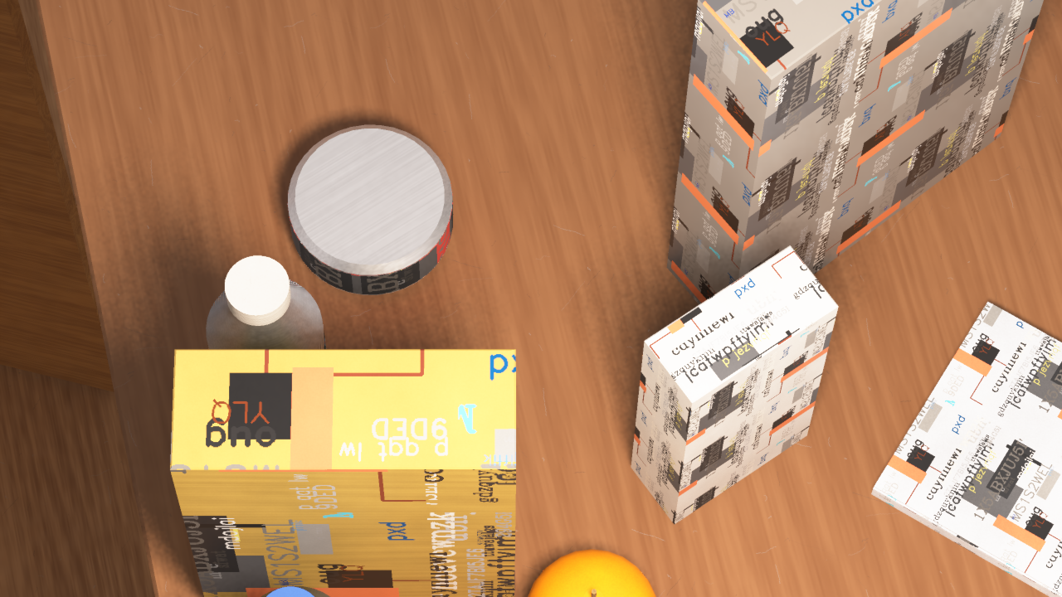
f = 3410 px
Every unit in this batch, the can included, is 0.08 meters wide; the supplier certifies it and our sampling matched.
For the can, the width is 0.08 meters.
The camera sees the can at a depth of 1.66 meters.
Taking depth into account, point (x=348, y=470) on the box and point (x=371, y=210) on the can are 0.24 meters apart.
